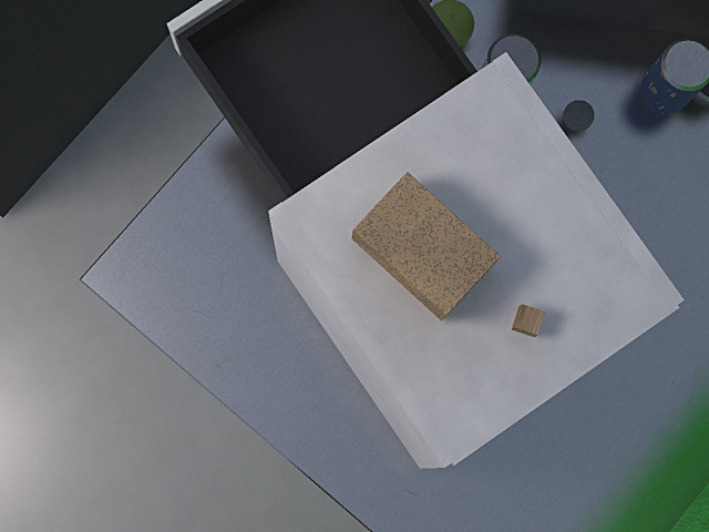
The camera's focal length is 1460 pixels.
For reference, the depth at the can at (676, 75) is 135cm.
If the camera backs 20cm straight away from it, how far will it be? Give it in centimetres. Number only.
155

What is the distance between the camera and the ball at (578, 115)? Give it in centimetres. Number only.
141

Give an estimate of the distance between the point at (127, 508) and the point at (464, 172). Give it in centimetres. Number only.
92

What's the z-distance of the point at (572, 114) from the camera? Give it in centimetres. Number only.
141

